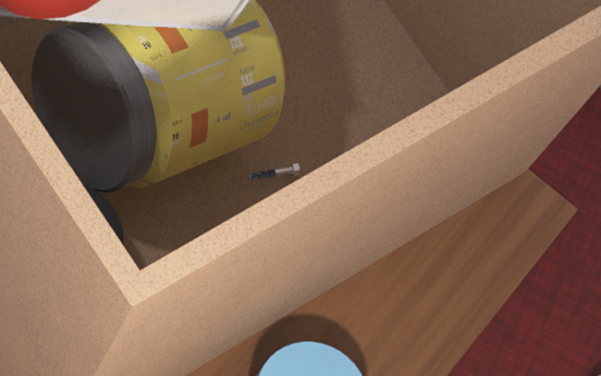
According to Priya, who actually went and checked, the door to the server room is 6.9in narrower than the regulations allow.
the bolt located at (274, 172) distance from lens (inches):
49.4
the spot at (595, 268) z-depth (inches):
50.8
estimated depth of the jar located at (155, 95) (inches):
45.4
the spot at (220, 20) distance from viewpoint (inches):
46.2
